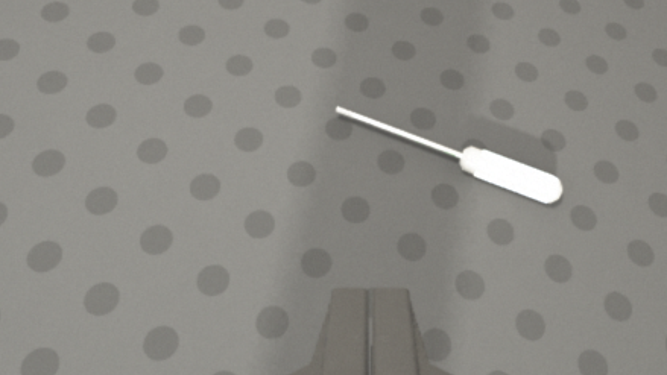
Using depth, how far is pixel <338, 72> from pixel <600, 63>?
The distance from pixel <338, 72> to pixel <600, 63> is 0.176m.
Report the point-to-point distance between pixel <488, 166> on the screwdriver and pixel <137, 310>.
Going straight from pixel <488, 166> on the screwdriver to pixel <137, 310> covers 0.193m.
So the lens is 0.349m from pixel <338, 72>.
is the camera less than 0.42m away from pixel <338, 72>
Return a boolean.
True
